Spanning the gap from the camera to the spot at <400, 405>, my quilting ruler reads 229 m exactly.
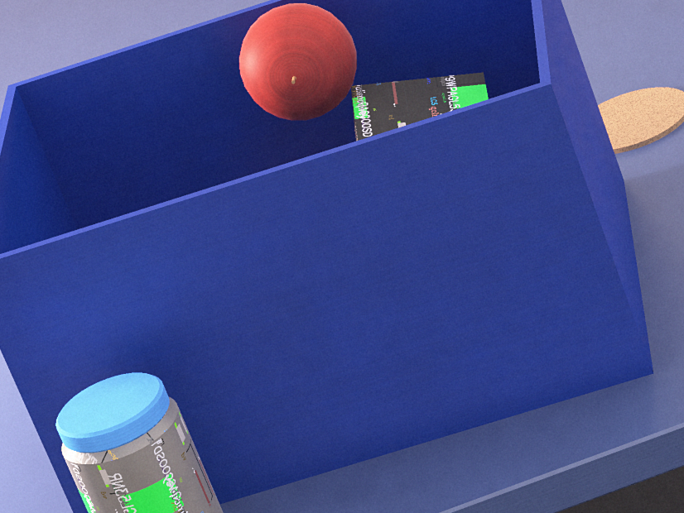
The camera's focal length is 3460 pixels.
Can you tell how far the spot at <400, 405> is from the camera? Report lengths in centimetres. That 229 m doesn't fit this picture. I'd estimate 229 cm.
